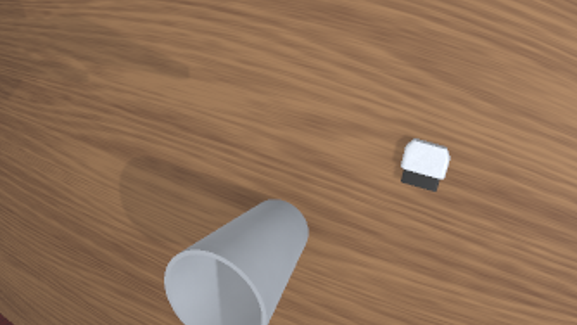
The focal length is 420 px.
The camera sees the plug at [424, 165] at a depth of 265 mm.
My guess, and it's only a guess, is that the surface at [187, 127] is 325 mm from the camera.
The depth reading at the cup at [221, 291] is 285 mm.
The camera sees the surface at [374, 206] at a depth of 297 mm.
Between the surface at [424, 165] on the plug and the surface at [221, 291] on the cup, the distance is 166 mm.
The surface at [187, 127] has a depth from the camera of 338 mm.
